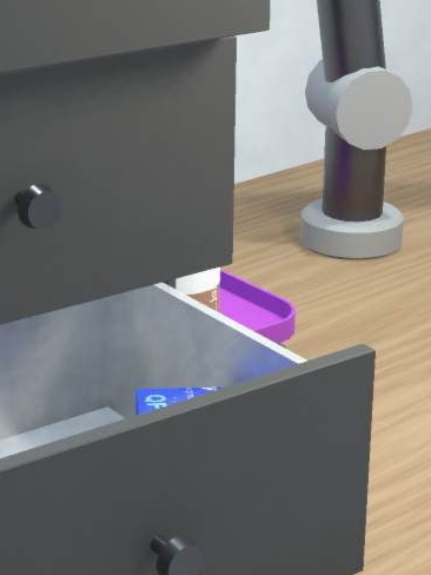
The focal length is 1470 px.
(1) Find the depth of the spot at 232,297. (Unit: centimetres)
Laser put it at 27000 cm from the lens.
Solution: It looks closer to 140.6 cm, so I'd double-check that 27000 cm.
